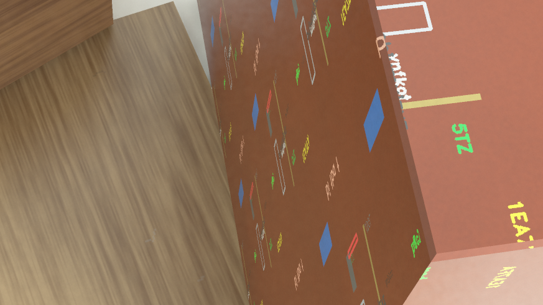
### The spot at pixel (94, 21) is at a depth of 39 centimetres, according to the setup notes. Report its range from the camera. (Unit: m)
0.39 meters

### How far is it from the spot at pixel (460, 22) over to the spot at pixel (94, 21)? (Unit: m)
0.237 meters

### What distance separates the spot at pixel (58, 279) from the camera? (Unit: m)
0.363 meters

